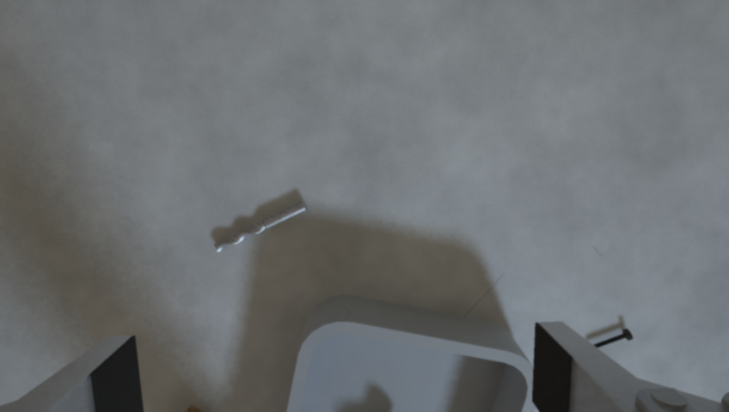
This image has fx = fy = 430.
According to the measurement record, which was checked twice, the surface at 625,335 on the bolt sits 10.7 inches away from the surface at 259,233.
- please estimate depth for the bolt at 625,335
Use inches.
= 12.4
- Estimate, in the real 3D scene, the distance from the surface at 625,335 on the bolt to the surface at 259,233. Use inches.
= 10.7
